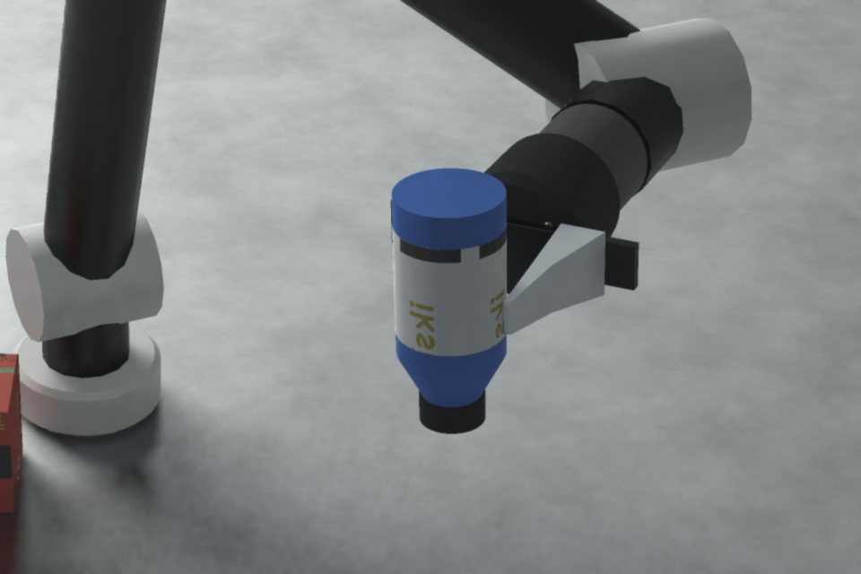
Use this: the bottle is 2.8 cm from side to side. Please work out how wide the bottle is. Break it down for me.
Actual size ≈ 2.8 cm (as stated)
There's nothing to calculate: the width is 2.8 cm.
